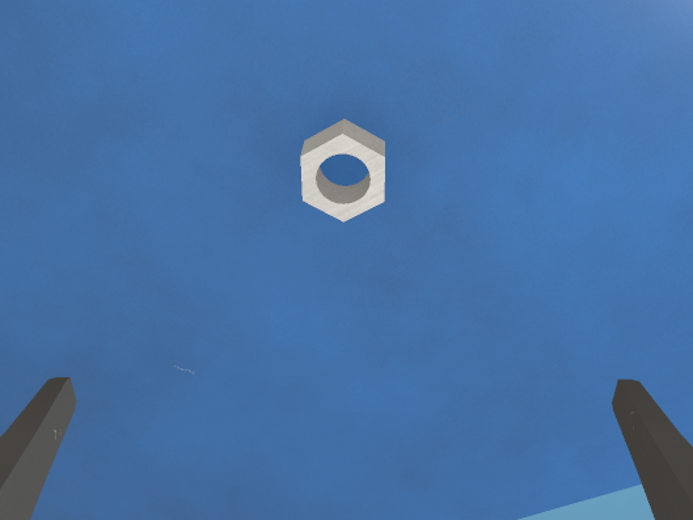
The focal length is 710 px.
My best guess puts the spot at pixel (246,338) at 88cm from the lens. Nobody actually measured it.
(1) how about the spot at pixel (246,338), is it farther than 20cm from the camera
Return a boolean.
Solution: true
